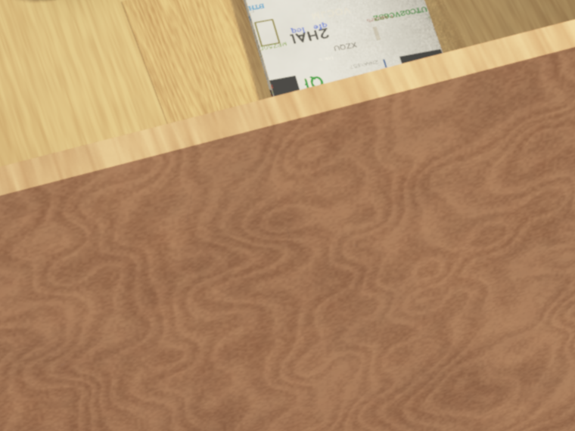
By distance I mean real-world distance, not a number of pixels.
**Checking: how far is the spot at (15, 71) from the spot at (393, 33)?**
0.34 m

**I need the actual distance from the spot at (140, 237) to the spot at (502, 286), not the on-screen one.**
0.29 m

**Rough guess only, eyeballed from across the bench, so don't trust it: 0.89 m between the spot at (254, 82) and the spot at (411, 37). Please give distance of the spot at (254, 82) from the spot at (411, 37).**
0.15 m

